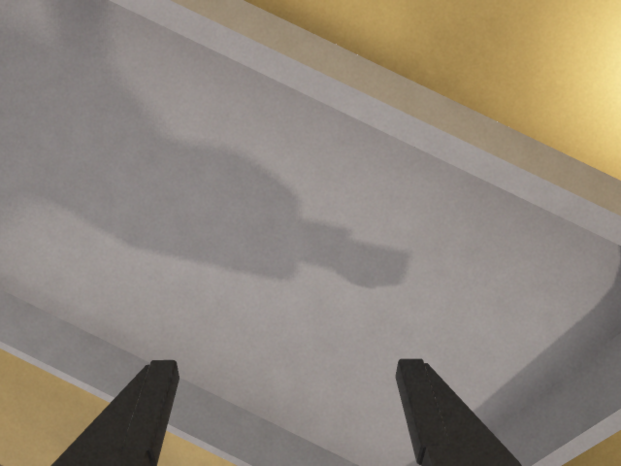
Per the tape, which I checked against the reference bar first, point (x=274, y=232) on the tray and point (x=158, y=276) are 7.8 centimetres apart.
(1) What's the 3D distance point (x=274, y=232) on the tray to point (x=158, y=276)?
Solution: 7.8 centimetres
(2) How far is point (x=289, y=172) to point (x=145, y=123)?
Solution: 6.6 centimetres
